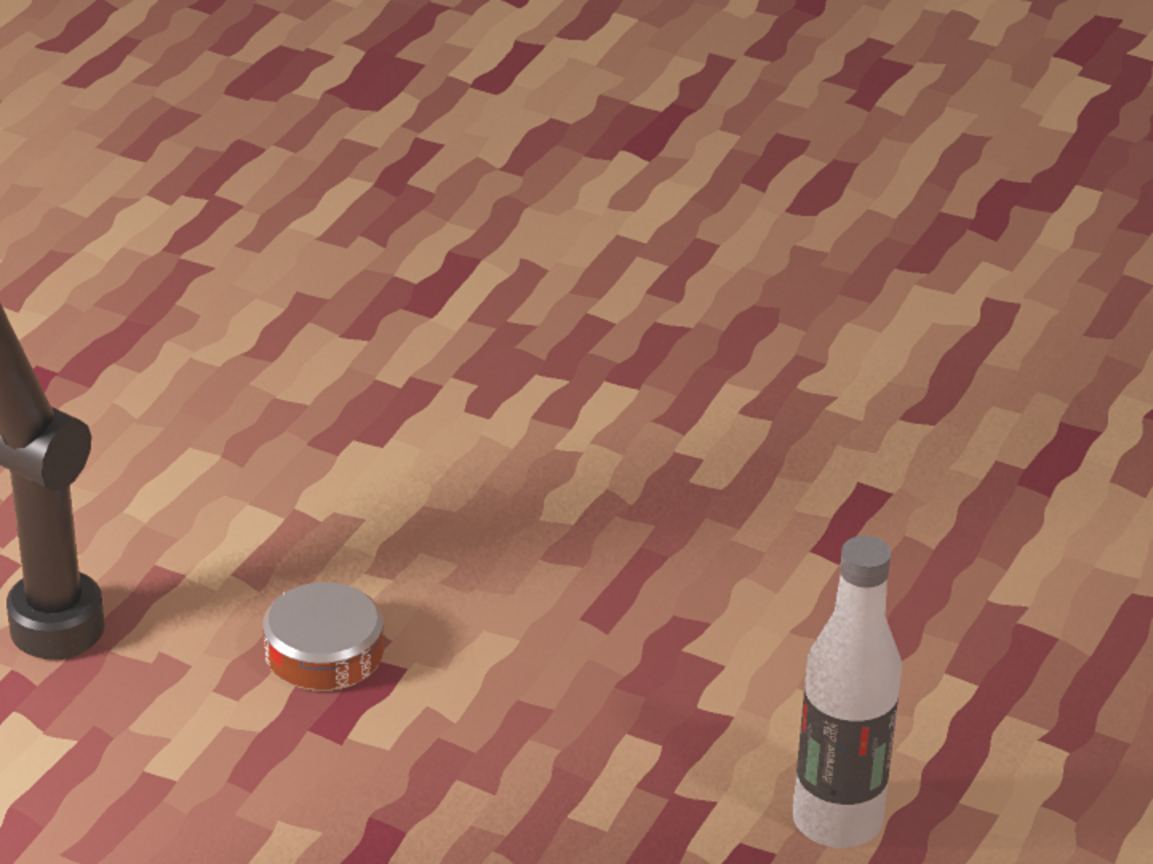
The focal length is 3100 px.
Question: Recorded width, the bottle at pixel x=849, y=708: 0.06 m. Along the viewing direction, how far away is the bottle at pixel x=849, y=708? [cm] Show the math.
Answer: Actual span ≈ 6.0 cm (given)
Opposite edges: (804, 687), (898, 696)
Span in pixels = √((898 - 804)² + (696 - 687)²) = 94 px
Depth = focal length × actual span / span in pixels = 3100 × 6.0 / 94 = 197.9 cm
